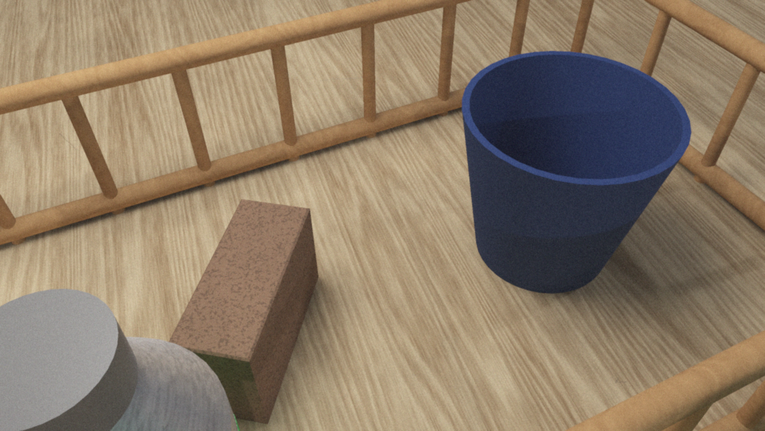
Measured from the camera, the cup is 29.3 cm away.
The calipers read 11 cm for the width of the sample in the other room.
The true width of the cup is 8.2 cm.
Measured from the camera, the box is 21.9 cm away.
